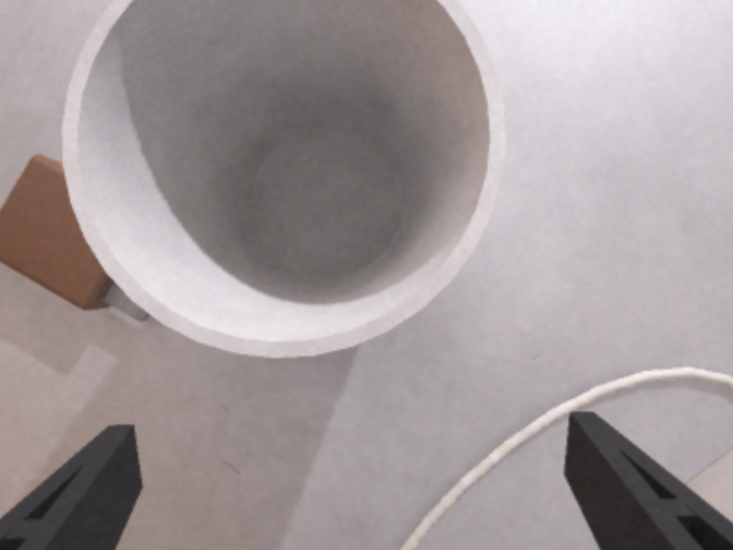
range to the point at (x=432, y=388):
20.9 cm
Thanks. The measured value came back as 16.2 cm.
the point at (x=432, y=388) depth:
16.2 cm
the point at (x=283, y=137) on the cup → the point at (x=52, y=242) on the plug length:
6.5 cm
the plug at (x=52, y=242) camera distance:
15 cm
